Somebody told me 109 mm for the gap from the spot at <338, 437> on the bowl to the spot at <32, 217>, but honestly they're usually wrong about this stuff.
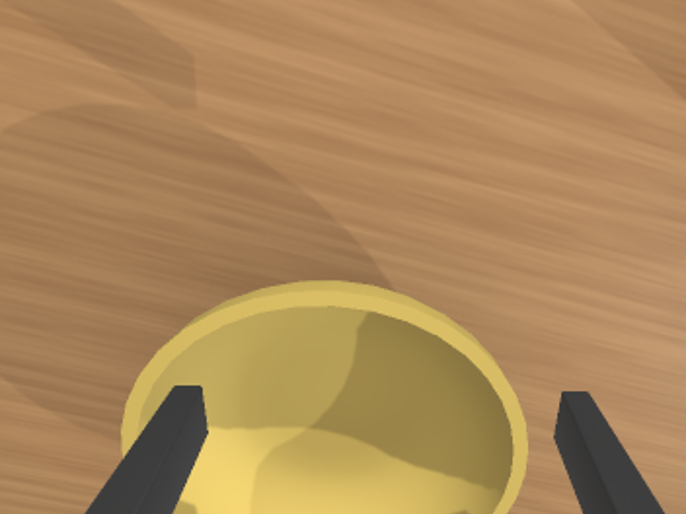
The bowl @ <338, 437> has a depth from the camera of 136 mm.
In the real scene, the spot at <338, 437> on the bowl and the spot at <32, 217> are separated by 82 mm, point to point.
